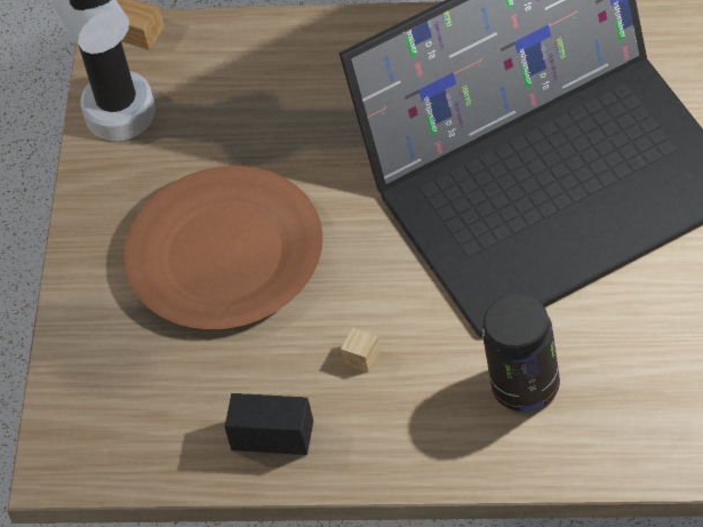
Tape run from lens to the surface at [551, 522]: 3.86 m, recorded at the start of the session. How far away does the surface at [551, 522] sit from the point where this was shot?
3.86 m

